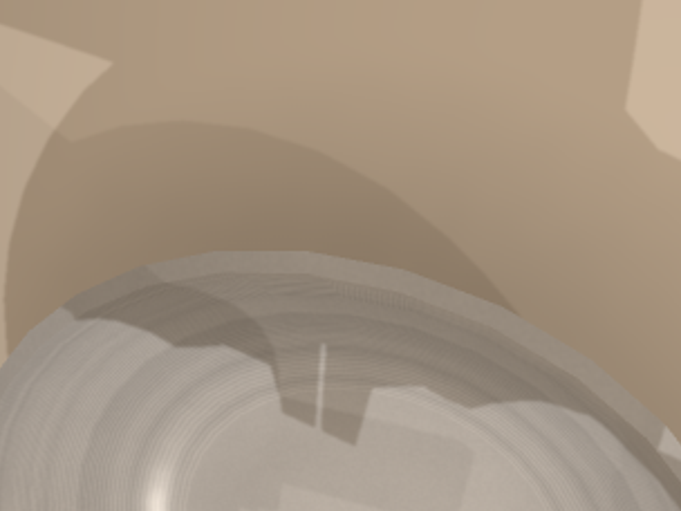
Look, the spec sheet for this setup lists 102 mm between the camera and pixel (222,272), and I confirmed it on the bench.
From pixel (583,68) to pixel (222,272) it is 61 mm.
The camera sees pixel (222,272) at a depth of 102 mm.
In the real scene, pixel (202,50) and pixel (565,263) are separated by 70 mm, point to point.
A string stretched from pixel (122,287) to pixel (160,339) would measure 22 mm.
